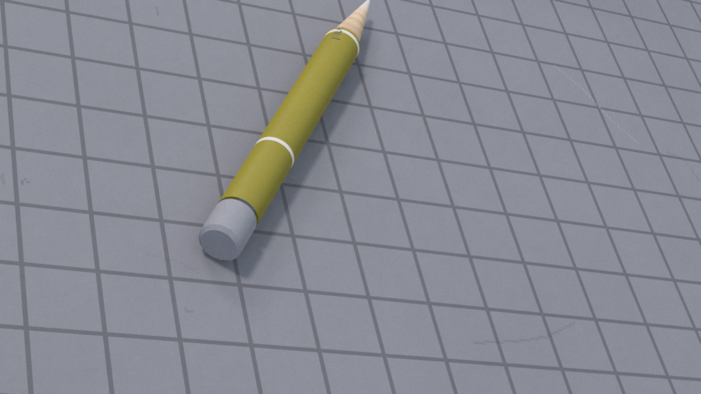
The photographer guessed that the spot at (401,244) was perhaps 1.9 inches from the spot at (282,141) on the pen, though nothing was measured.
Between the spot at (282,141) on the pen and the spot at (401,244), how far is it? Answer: 1.6 inches
